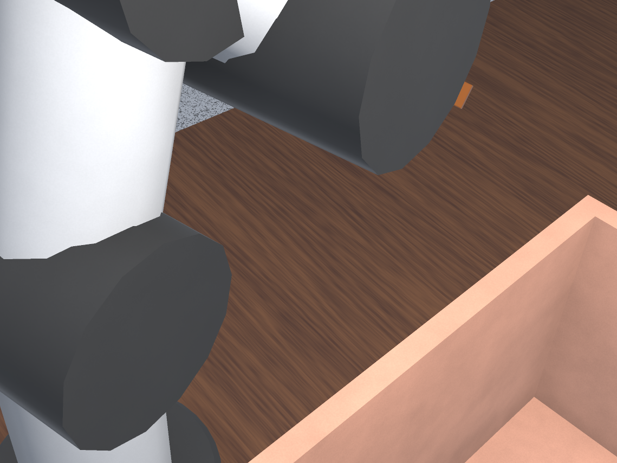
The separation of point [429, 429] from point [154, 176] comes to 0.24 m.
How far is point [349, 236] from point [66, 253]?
0.434 m
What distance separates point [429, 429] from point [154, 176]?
0.24 m
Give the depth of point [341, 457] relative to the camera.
0.462 m
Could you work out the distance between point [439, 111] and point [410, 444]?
0.201 m
